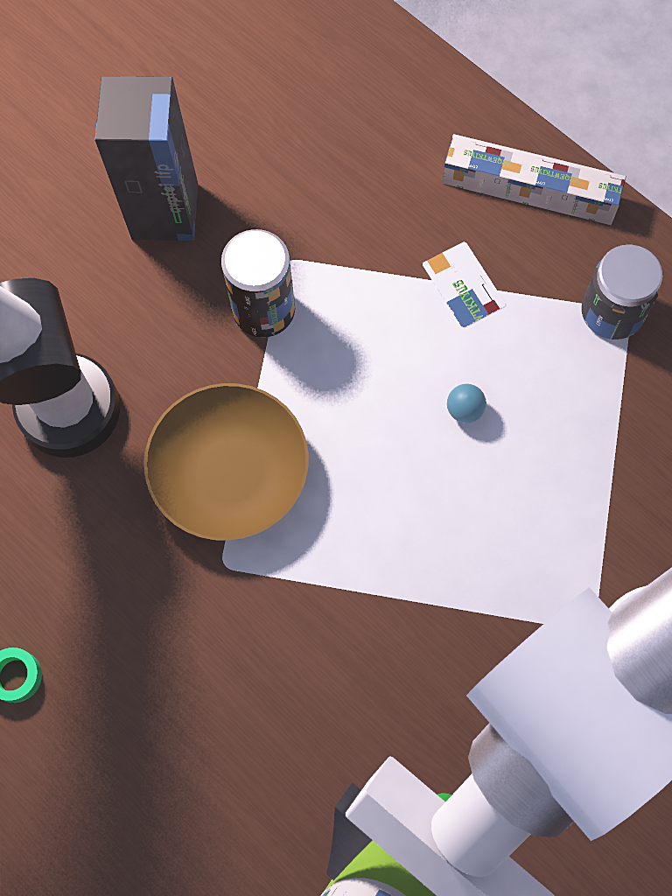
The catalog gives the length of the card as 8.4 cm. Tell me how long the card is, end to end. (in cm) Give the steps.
Actual span = 8.4 cm (from the question)
There's nothing to calculate: the length is 8.4 cm.
